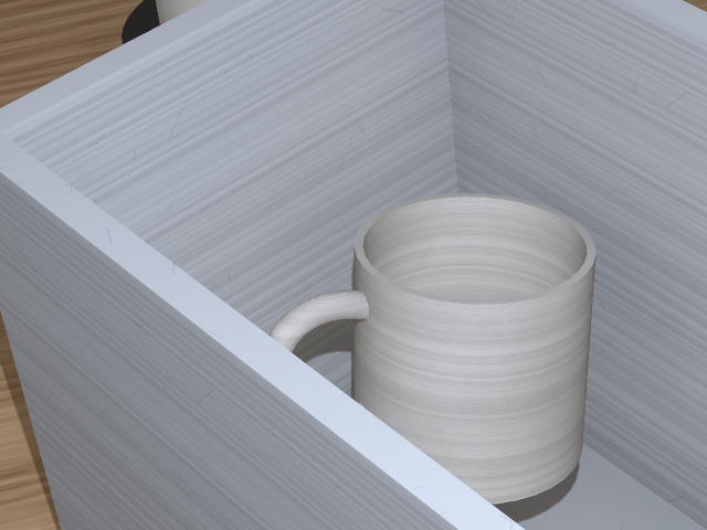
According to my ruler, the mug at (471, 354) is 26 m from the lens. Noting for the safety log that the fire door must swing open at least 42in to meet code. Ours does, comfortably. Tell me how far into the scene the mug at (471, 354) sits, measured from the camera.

About 26in, going by the photo. Is 26 m a typo?

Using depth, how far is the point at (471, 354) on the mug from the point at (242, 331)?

Approximately 6in.

